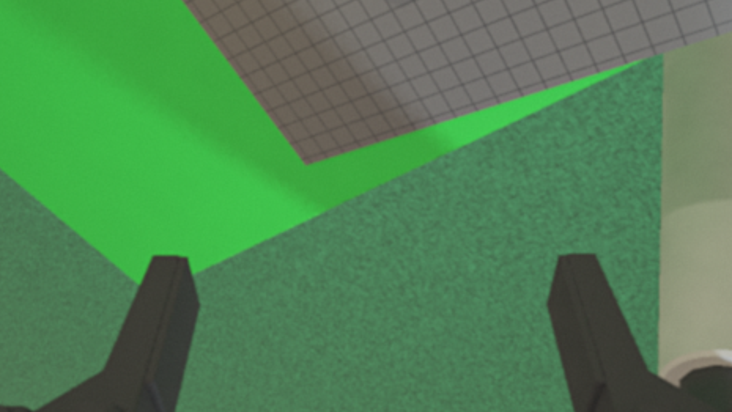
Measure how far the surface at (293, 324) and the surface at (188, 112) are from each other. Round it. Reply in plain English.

The direct distance between the surface at (293, 324) and the surface at (188, 112) works out to 182 centimetres.

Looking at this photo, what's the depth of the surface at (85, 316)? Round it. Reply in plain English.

The depth of the surface at (85, 316) is 272 centimetres.

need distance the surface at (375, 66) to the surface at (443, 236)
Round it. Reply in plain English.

Going straight from the surface at (375, 66) to the surface at (443, 236) covers 136 centimetres.

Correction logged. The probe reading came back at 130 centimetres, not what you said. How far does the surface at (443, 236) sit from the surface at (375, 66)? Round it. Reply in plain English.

Measured point to point, the surface at (375, 66) and the surface at (443, 236) are 130 centimetres apart.

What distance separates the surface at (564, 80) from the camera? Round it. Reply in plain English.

The scene depth at the surface at (564, 80) is 38 centimetres.

